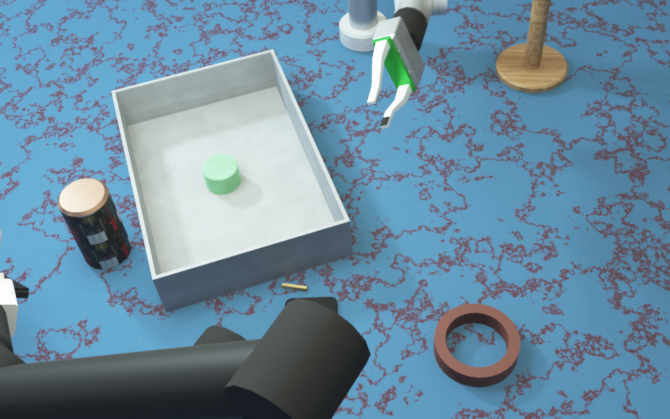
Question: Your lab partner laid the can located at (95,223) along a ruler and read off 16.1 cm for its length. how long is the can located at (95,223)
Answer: 16.1 cm

